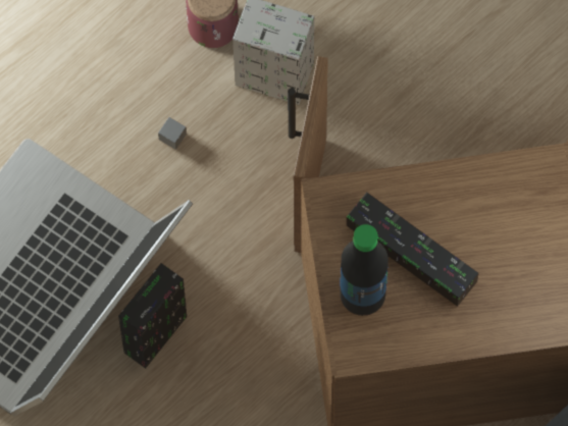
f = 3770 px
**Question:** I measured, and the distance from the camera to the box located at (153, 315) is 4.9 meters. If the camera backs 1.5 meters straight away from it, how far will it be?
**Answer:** 6.4 meters.

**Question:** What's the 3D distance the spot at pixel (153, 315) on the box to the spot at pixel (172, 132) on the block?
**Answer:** 0.3 meters.

